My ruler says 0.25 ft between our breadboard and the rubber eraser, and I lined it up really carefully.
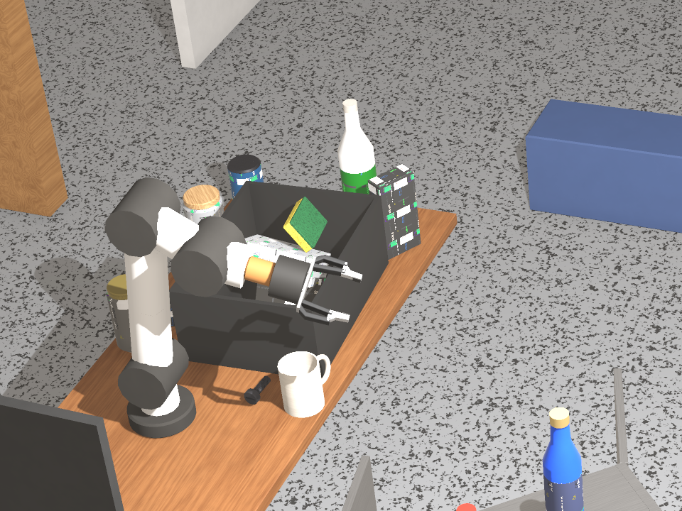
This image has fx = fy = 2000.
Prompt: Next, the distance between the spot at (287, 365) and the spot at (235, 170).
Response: About 2.2 ft.

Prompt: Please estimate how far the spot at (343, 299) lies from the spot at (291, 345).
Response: About 0.5 ft.

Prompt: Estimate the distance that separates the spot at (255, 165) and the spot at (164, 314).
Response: About 2.5 ft.

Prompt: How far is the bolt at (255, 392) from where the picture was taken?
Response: About 12.6 ft.

